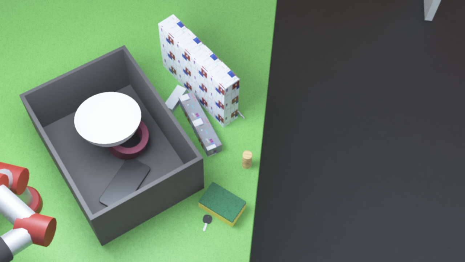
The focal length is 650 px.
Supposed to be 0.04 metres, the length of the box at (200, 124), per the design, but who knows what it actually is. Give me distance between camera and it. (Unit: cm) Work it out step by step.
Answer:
Real span ≈ 19.4 cm
Opposite edges: (184, 94), (216, 153)
Apparent span = √((216 − 184)² + (153 − 94)²) = 67 px
Depth = focal length × real span / apparent span = 650 × 19.4 / 67 = 188.2 cm
